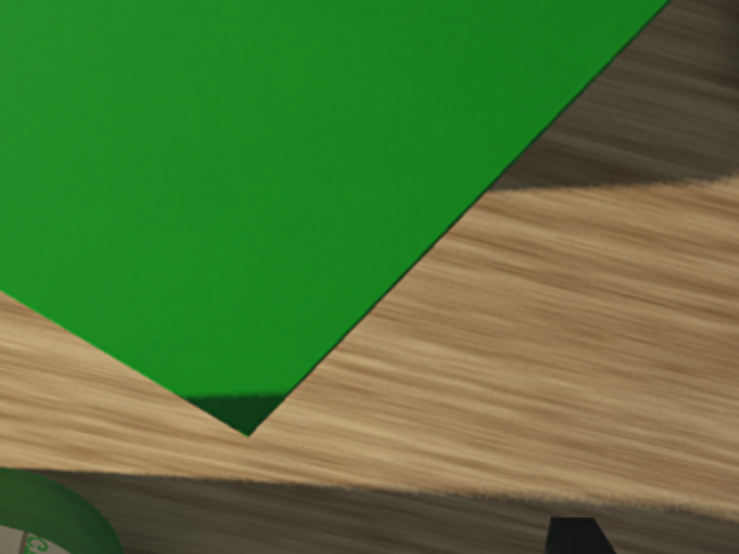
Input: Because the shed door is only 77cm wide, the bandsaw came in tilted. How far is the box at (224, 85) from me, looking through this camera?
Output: 12.4cm.
